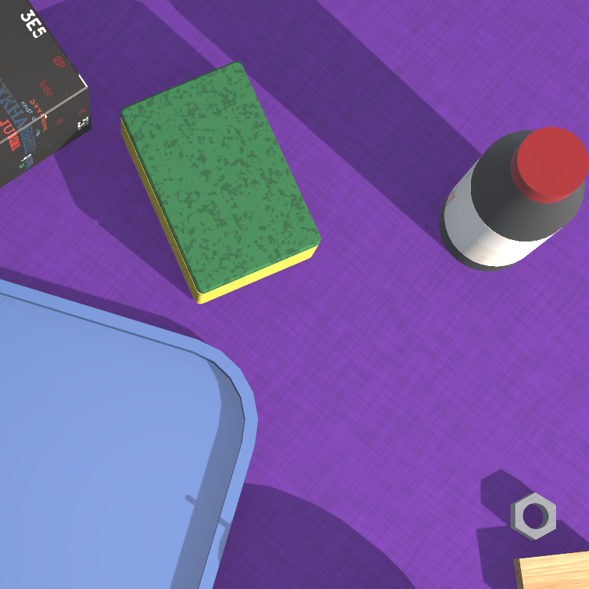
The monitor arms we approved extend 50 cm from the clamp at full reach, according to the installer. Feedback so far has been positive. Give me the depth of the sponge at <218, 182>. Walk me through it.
True size ~ 6.6 cm
Edges: (155, 209), (282, 153)
Apparent size = sqrt((282 - 155)**2 + (209 - 153)**2) = 139 px
Focal length ~ 1650 px
Distance from the camera = focal length * true size / apparent size = 1650 * 6.6 / 139 = 78.3 cm
